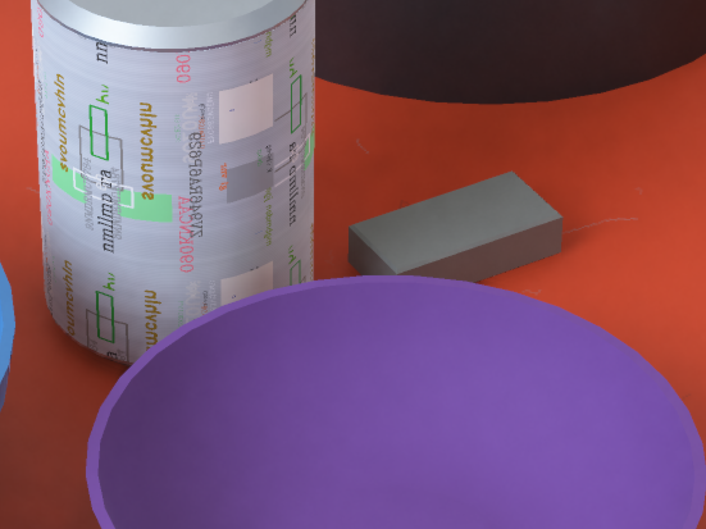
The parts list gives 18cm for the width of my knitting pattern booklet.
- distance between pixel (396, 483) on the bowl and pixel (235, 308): 6cm.
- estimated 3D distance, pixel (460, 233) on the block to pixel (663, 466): 13cm.
